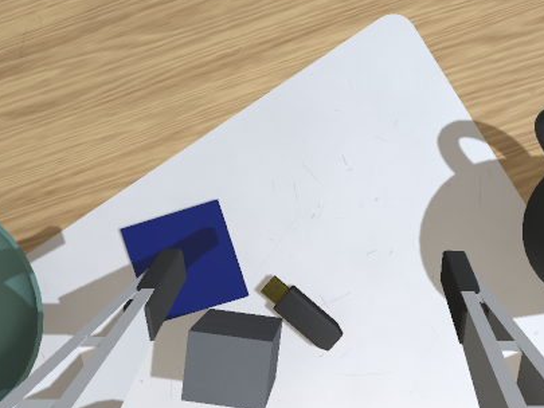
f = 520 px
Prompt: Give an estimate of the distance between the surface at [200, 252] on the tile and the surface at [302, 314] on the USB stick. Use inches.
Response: 2.8 inches

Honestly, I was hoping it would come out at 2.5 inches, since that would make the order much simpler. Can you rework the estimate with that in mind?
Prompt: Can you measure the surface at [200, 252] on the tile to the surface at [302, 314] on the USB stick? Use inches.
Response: 2.8 inches

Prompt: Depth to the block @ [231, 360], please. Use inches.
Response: 10.8 inches

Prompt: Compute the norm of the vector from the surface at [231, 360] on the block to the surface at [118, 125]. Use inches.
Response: 6 inches

